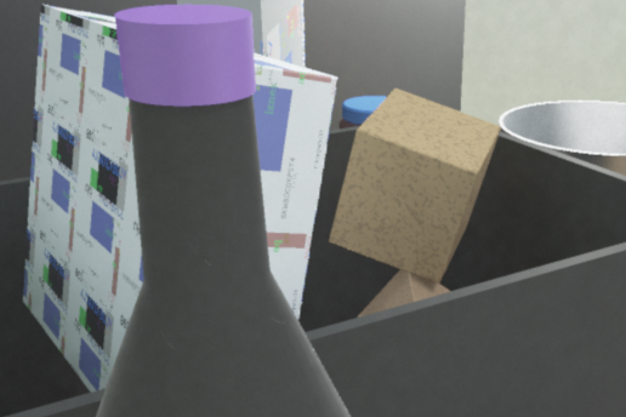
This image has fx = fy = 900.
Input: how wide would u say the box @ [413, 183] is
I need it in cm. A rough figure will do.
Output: 7 cm
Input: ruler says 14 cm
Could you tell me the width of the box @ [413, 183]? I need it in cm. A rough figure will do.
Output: 14 cm
